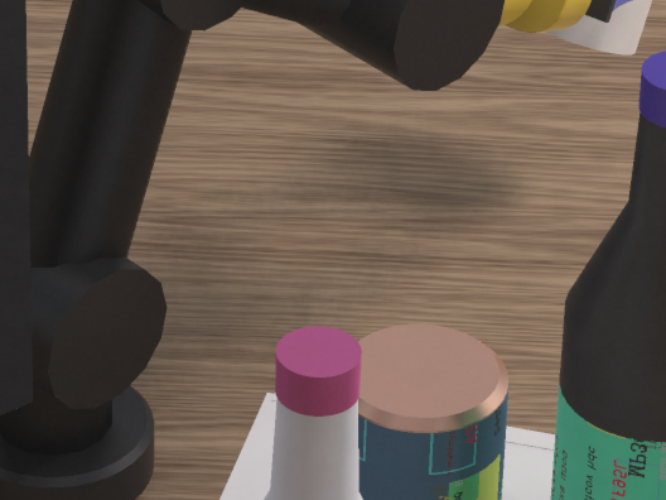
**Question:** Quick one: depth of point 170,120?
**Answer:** I'd estimate 2.66 metres.

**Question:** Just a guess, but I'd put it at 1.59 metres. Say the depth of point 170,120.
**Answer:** Estimated at 2.66 metres.

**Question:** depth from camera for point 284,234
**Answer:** It's roughly 2.56 metres from the lens.

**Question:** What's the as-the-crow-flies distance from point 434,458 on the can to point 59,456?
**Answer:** I get 0.58 metres.

